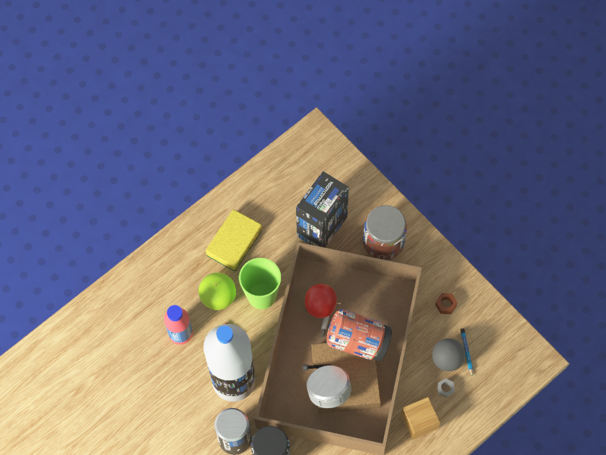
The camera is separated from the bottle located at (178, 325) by 271 cm.
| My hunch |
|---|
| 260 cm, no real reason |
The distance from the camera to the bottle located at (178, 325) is 271 cm.
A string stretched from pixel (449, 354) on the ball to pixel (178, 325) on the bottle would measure 54 cm.
